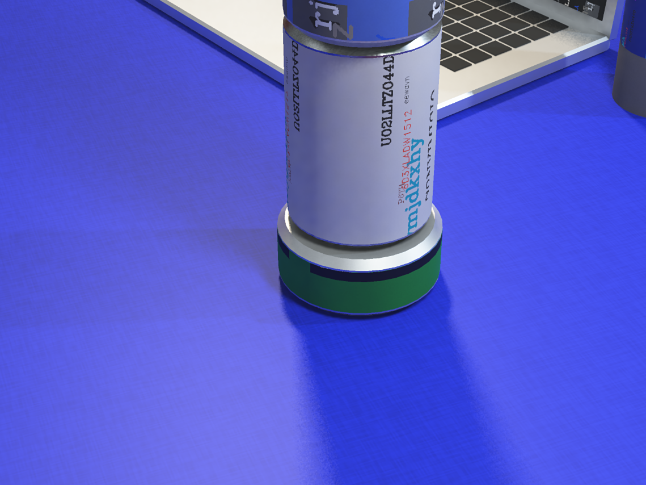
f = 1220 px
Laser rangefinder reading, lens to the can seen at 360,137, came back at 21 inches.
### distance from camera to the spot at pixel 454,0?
33.8 inches from the camera.

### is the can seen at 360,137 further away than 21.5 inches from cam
no

